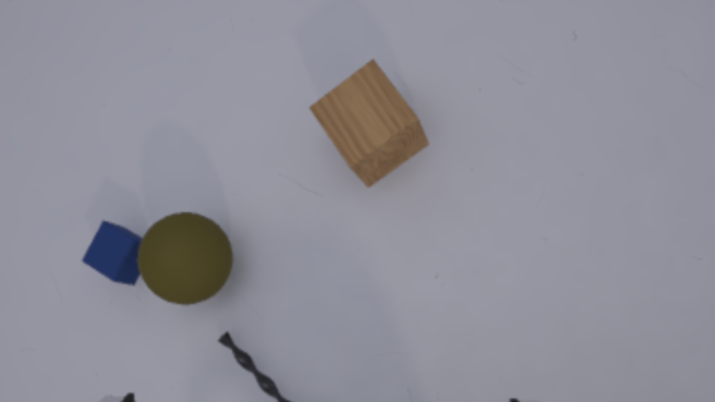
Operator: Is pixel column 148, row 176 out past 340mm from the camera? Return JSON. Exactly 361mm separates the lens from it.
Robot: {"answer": true}
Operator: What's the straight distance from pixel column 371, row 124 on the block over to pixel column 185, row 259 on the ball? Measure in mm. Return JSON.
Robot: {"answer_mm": 114}
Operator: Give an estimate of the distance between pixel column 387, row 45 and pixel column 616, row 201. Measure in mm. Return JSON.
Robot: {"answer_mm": 148}
